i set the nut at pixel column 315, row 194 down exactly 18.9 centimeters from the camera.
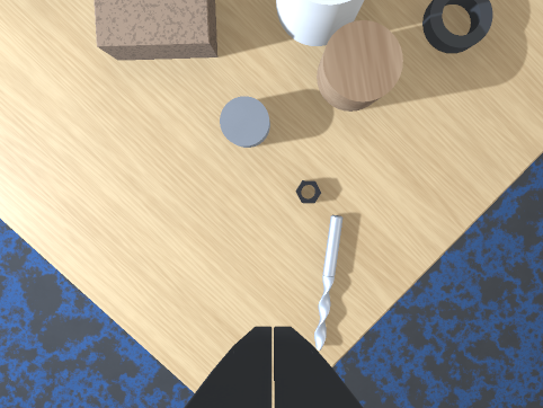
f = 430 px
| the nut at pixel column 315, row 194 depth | 18.9 centimeters |
